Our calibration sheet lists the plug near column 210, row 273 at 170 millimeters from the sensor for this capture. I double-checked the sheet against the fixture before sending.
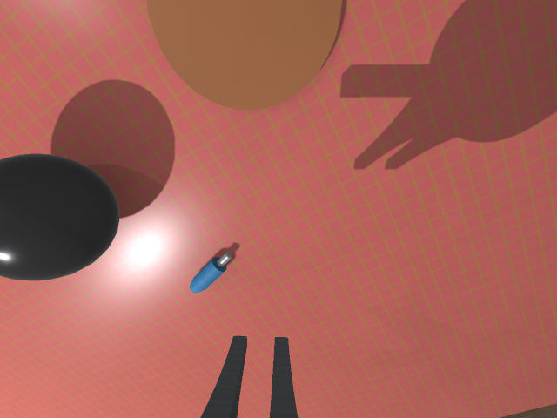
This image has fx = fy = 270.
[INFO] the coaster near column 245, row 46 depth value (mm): 125
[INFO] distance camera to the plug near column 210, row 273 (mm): 170
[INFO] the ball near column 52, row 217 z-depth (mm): 112
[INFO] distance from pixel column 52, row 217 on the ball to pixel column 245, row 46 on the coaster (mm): 114
